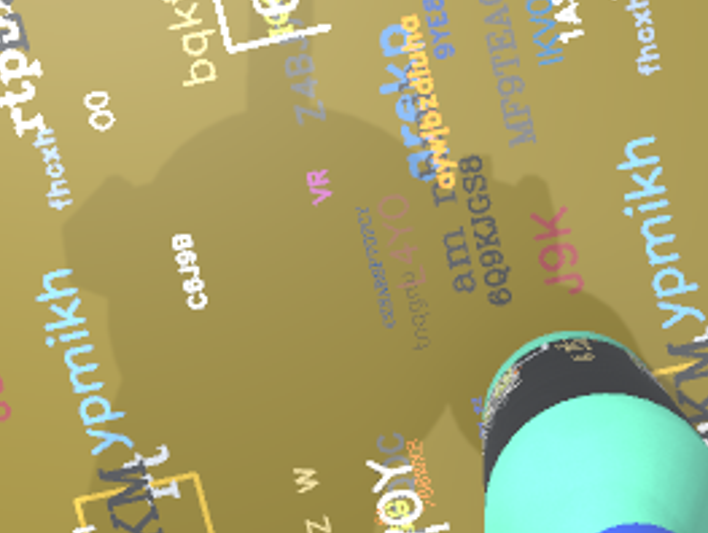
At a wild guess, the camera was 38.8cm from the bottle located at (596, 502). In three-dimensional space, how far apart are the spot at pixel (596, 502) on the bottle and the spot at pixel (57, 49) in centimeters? Around 23.4cm, point to point.
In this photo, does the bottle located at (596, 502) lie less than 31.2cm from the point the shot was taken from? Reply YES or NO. YES
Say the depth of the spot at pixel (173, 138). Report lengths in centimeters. It's 38.2cm away.
